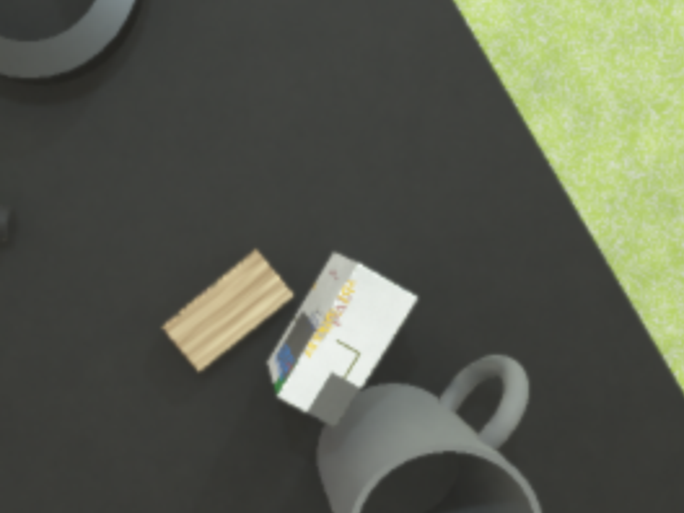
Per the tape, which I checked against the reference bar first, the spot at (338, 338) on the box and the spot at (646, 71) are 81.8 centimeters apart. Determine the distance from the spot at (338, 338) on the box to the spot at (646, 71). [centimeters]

81.8

